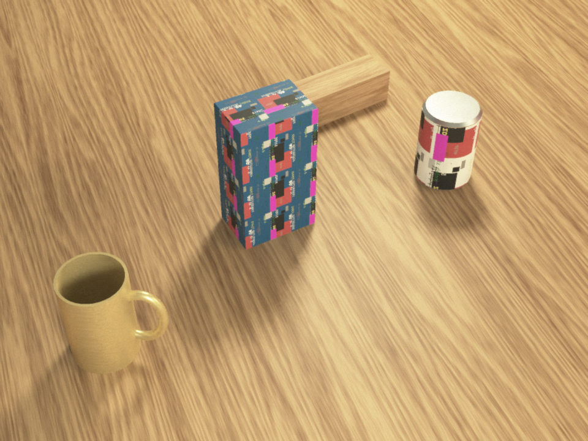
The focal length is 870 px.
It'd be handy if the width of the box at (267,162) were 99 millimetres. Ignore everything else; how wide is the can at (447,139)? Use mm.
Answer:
~72 millimetres
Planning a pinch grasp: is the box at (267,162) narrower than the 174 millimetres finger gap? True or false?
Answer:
True
